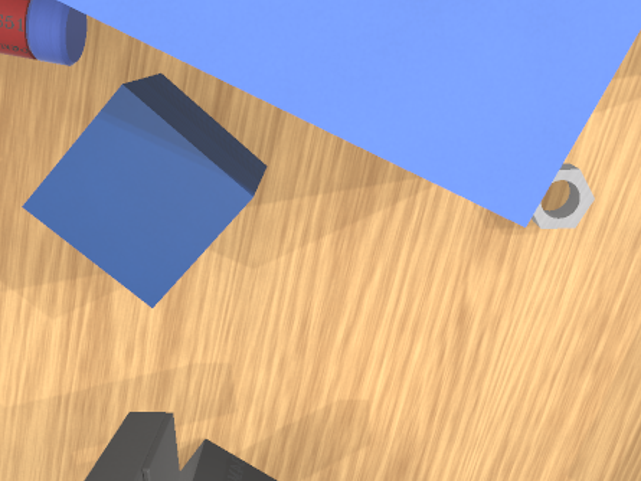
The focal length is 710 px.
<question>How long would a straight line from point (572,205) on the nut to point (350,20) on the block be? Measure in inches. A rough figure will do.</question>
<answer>It's about 4 inches.</answer>
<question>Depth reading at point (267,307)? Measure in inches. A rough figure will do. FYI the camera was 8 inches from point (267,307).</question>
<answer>Based on your figure, 8 inches.</answer>
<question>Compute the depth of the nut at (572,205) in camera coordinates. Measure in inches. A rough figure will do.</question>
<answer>It's 7 inches away.</answer>
